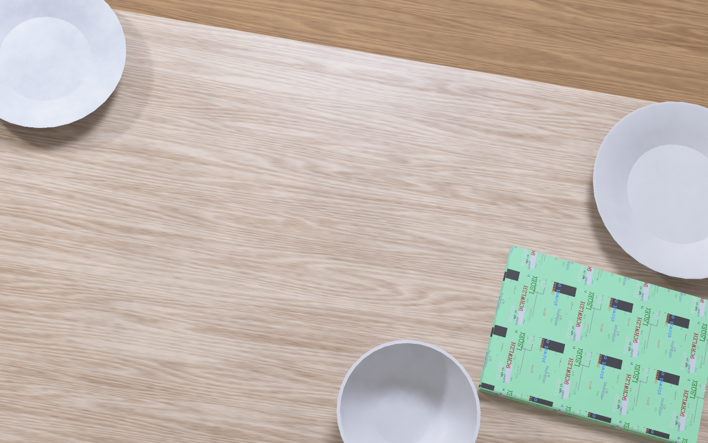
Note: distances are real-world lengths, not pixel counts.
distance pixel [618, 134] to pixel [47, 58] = 55.8 cm
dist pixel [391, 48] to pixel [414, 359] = 90.5 cm
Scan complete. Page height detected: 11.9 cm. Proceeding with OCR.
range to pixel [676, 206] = 124.4 cm
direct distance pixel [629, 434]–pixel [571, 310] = 12.6 cm
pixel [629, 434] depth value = 117.7 cm
